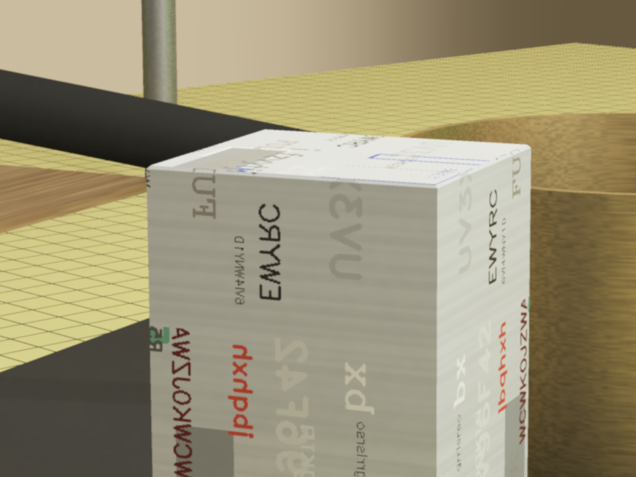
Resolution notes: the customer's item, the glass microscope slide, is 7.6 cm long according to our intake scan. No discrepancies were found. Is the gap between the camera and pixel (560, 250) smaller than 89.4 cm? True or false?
True
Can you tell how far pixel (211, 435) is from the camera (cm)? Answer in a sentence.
The camera sees pixel (211, 435) at a depth of 54.9 cm.
